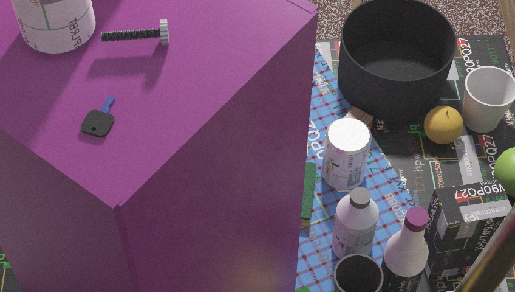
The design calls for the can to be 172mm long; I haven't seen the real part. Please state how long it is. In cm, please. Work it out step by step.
Depth ≈ 137.6 cm
Edges: (342, 189), (350, 118)
Size in the image = √((350 − 342)² + (189 − 118)²) = 71 px
Focal length ≈ 840 px
Physical size = depth × size in the image / focal length = 137.6 × 71 / 840 = 11.6 cm
